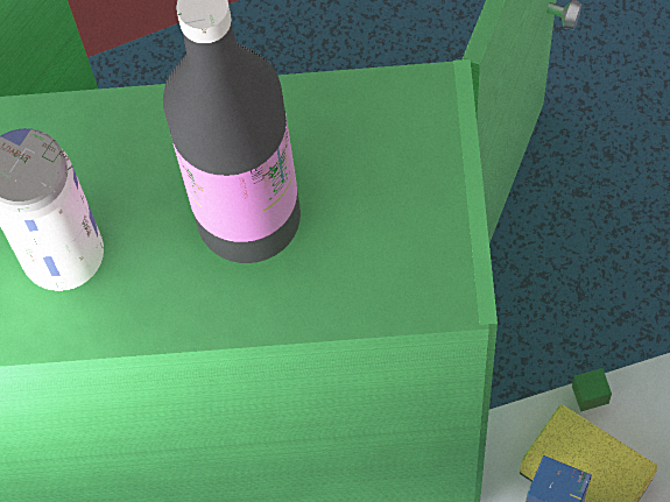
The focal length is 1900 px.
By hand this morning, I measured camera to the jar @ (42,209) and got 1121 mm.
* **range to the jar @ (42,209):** 1121 mm
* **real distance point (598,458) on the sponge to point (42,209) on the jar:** 650 mm
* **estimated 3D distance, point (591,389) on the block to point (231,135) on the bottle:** 649 mm
